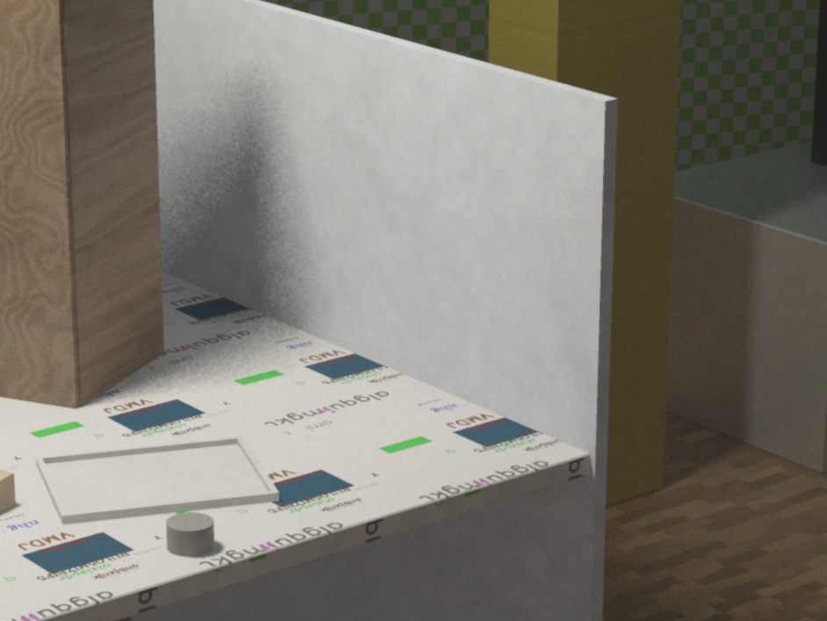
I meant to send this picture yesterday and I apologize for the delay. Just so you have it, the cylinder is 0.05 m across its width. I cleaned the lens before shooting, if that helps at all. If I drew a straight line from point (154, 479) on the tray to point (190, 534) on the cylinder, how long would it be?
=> 0.22 m
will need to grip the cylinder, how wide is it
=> 0.05 m
